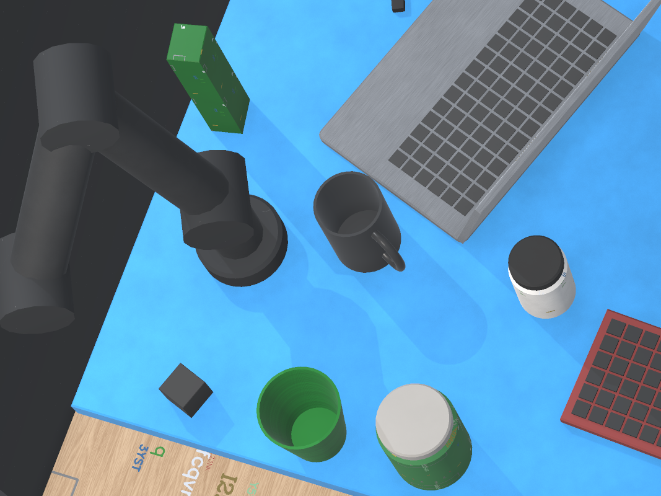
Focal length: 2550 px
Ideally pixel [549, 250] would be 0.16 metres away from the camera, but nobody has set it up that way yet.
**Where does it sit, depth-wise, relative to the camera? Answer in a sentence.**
Pixel [549, 250] is at a depth of 2.62 metres.

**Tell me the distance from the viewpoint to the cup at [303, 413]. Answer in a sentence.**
The distance from the camera to the cup at [303, 413] is 2.72 metres.

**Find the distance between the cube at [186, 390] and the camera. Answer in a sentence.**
The camera sees the cube at [186, 390] at a depth of 2.72 metres.

